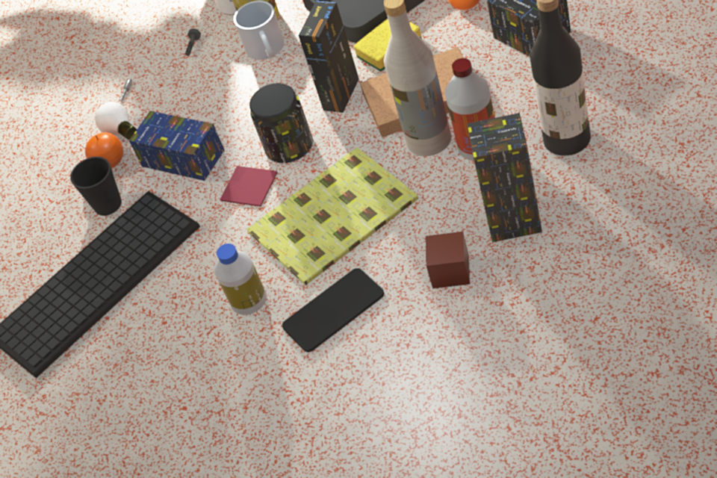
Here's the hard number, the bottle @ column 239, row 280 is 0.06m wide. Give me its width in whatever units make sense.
0.06m
